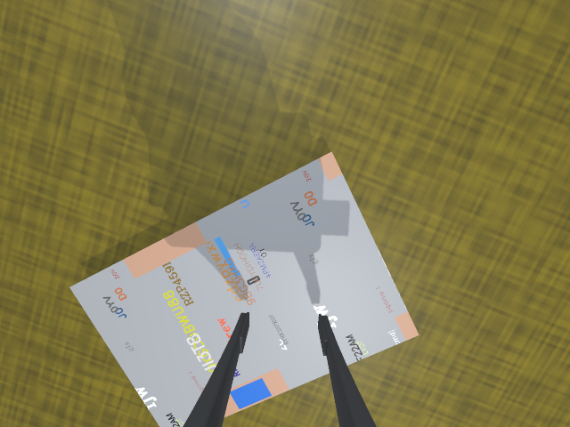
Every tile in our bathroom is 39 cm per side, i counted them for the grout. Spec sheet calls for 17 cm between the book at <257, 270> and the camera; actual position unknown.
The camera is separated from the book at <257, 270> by 18 cm.
